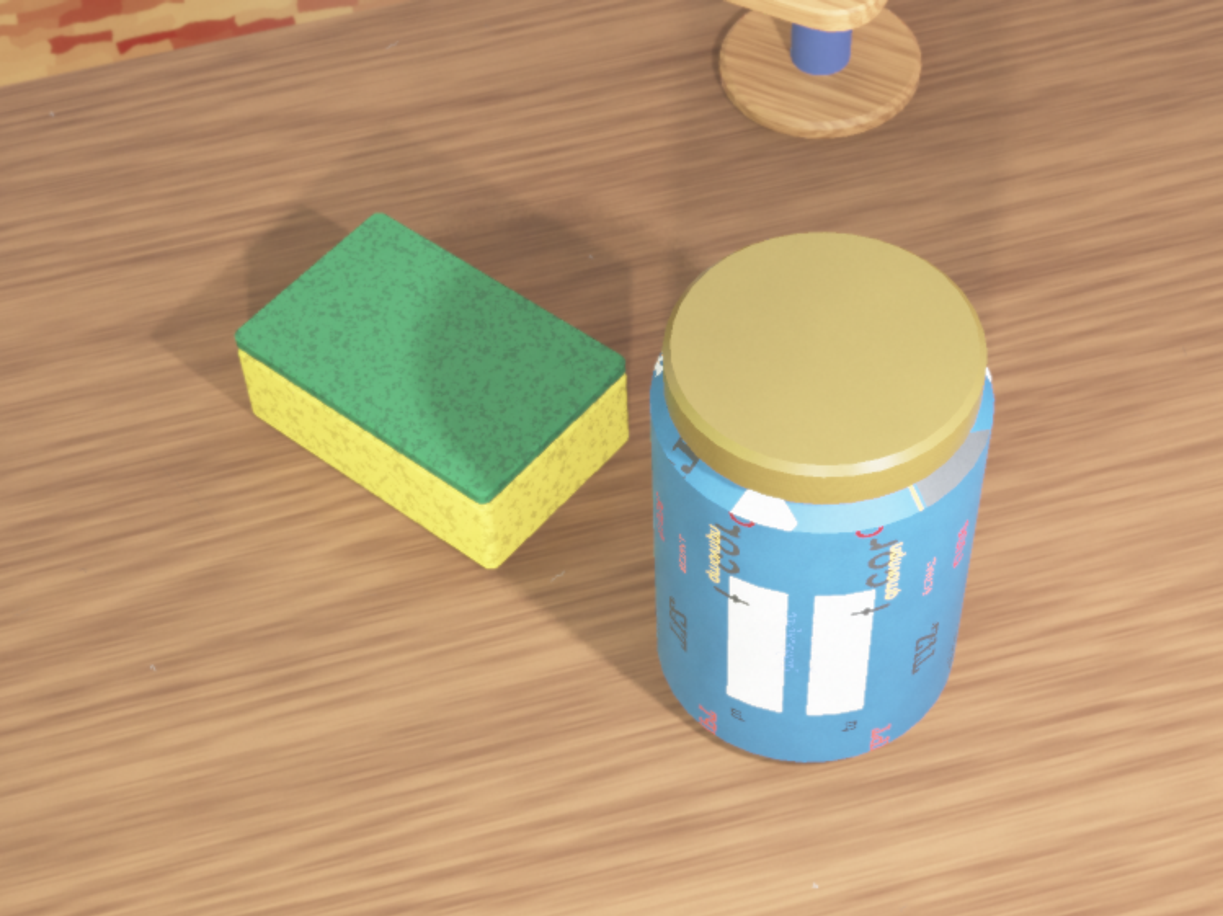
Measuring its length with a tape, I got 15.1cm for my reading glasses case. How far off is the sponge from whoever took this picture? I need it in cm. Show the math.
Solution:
Actual size ≈ 11.3 cm
Edge pixels: (288, 285), (583, 481)
Size in pixels = sqrt((583 - 288)^2 + (481 - 285)^2) = 354 px
Focal length ≈ 2300 px
Distance = focal length * actual size / size in pixels = 2300 * 11.3 / 354 = 73.4 cm
